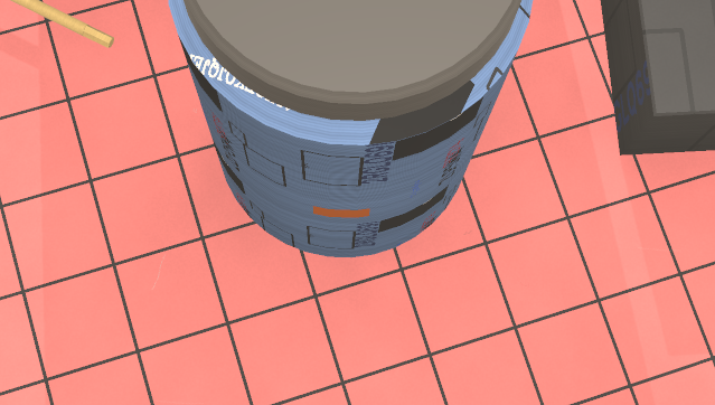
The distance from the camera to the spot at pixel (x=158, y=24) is 40.3 cm.
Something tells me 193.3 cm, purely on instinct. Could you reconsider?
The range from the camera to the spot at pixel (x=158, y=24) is 40.3 cm.
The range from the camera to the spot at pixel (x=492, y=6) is 24.2 cm.
